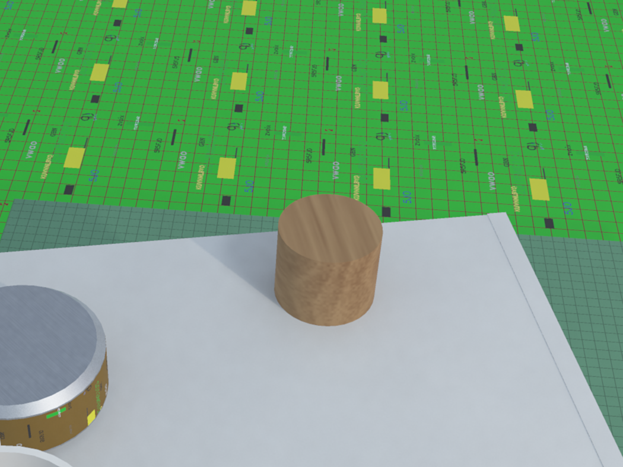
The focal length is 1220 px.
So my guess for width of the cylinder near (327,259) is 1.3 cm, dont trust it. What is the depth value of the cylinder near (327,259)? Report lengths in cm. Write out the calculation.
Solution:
True span ≈ 5.1 cm
Opposite edges: (276, 256), (378, 263)
Span in the image = √((378 − 276)² + (263 − 256)²) = 102 px
Distance = focal length × true span ÷ span in the image = 1220 × 5.1 ÷ 102 = 61.0 cm
